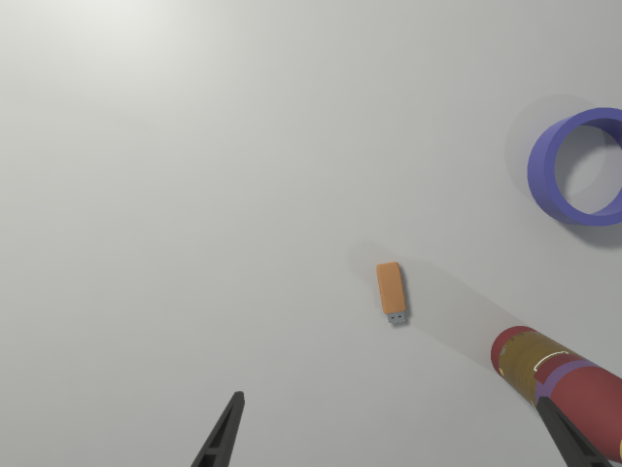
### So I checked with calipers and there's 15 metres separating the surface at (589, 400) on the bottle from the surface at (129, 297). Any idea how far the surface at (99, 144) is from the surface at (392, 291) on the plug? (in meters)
approximately 0.274 metres

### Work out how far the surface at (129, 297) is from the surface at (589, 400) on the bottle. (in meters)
It looks closer to 0.341 metres, so I'd double-check that 15 metres.

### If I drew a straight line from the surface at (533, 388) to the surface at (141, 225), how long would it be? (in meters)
approximately 0.327 metres

